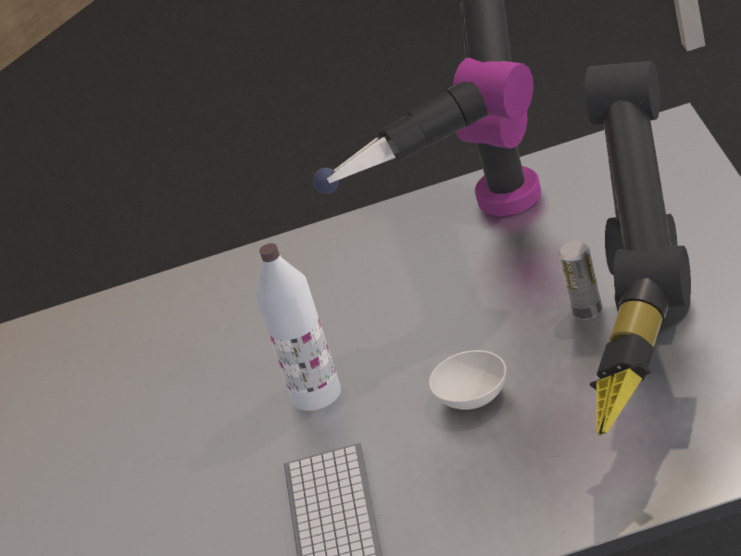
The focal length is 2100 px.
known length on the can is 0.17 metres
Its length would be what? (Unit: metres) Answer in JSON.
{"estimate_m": 0.17}
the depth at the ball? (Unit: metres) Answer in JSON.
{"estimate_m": 4.18}
